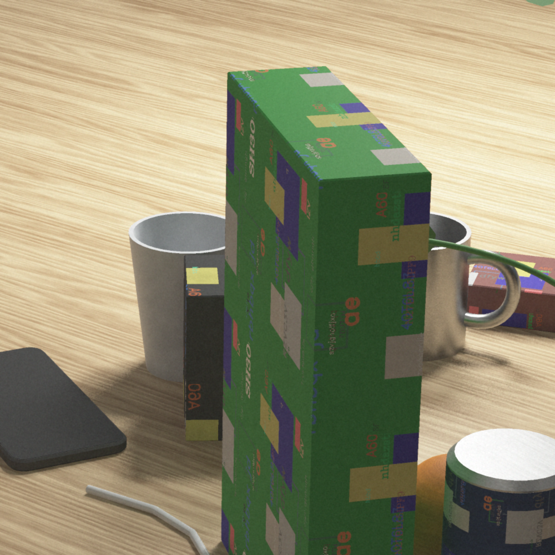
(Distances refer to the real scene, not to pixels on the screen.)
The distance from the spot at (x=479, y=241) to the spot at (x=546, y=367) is 23.6 centimeters.
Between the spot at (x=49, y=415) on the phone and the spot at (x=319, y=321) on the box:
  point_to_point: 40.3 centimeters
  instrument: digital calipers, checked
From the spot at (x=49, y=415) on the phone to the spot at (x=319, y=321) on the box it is 40.3 centimeters.
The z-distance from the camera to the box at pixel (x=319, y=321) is 106.6 centimeters.
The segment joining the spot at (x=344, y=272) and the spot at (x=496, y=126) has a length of 97.6 centimeters.
